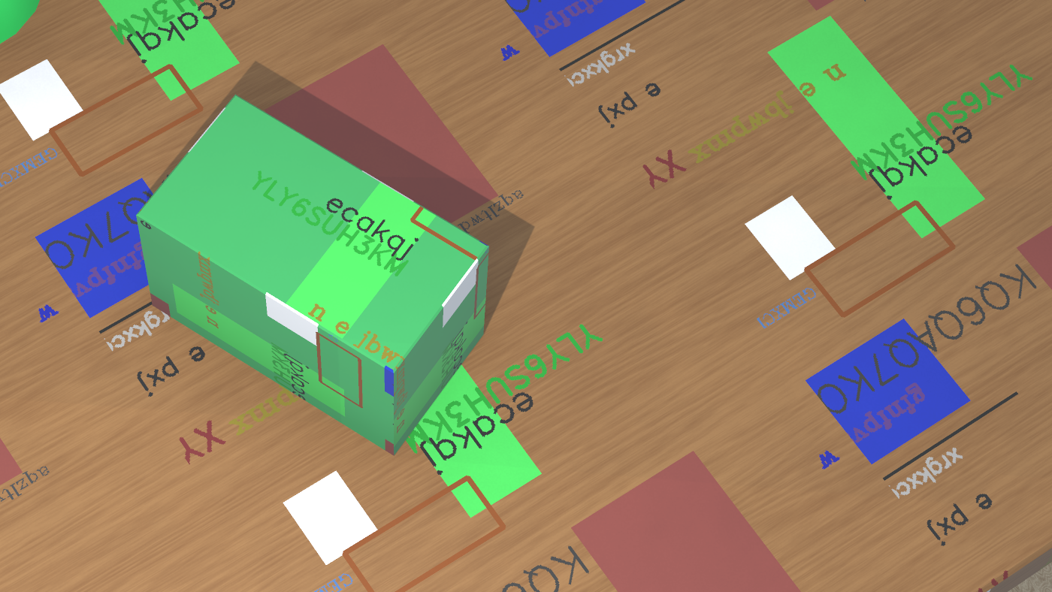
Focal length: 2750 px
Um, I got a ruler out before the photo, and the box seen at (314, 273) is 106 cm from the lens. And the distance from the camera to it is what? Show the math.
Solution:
Distance from the camera ~ 106.0 cm (your figure)
So the depth is 106.0 cm.
